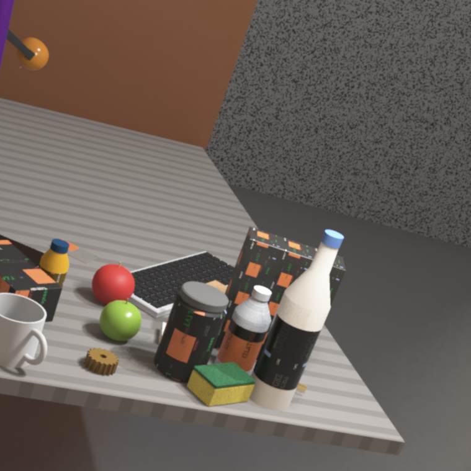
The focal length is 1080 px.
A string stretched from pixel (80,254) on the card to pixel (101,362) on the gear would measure 0.45 m.
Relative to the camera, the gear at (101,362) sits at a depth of 1.66 m.
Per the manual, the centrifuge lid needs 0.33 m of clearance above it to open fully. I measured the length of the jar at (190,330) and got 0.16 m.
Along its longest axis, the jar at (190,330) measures 0.16 m.
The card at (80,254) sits 2.05 m from the camera.
